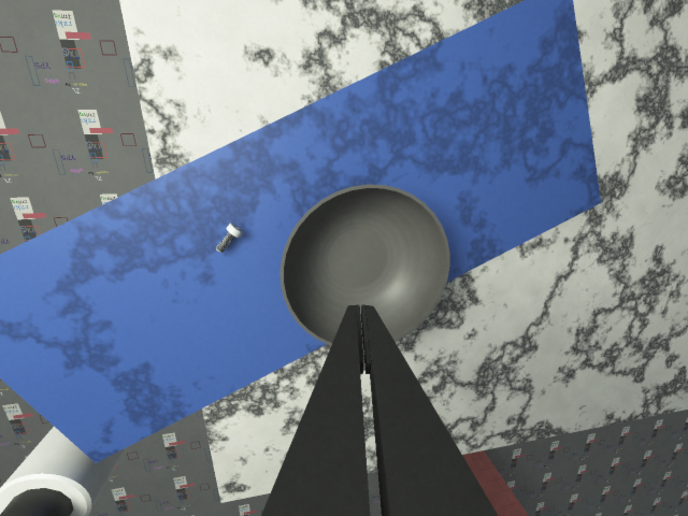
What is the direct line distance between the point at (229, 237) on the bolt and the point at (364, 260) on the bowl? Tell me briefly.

139 millimeters

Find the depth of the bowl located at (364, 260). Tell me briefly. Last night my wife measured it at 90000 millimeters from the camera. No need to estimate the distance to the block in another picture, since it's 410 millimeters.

90000 millimeters can't be right. It looks like about 331 millimeters.

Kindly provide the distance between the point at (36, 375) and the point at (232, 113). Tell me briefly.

Just about 324 millimeters.

